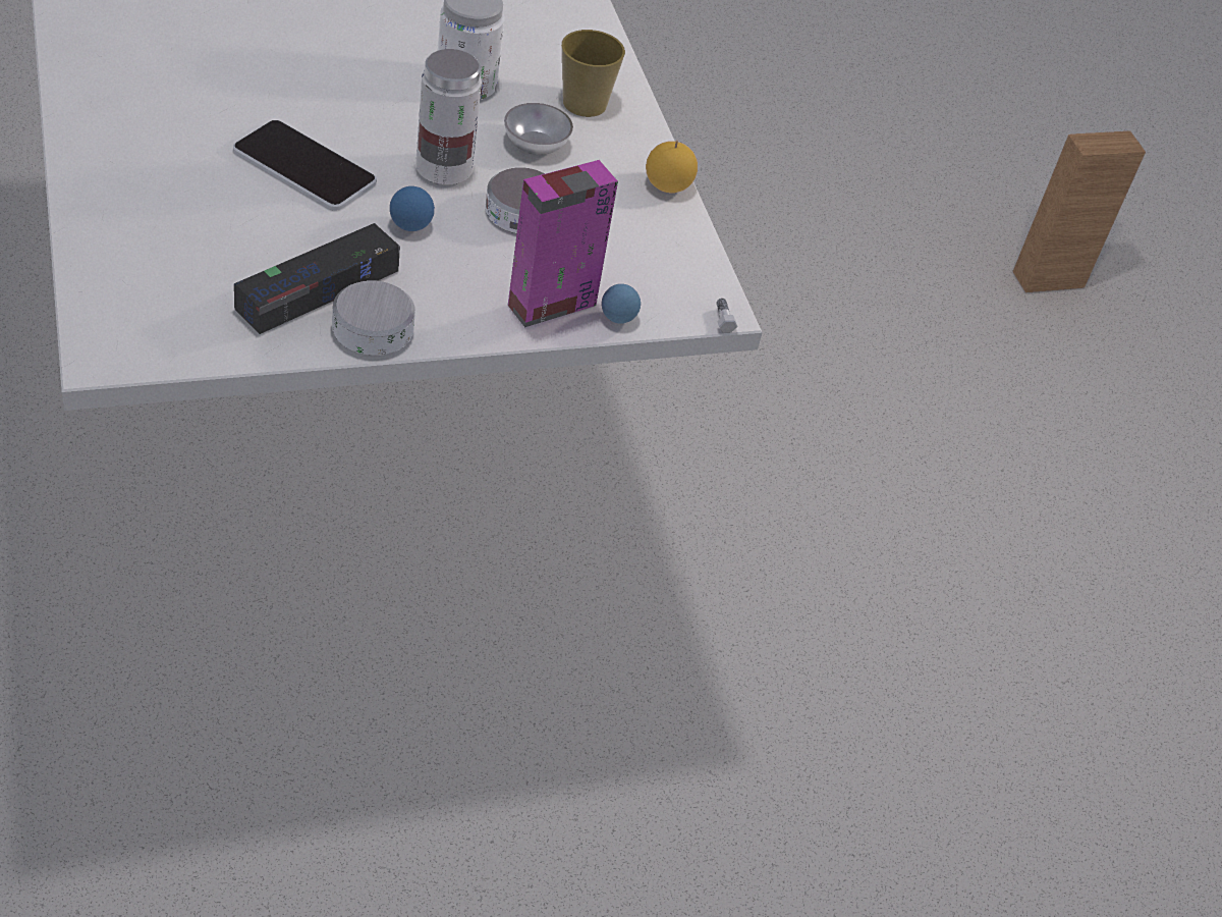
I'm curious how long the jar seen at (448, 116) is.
0.16 m
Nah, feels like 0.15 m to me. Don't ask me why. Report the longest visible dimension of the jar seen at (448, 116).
0.16 m
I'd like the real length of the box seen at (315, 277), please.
0.19 m
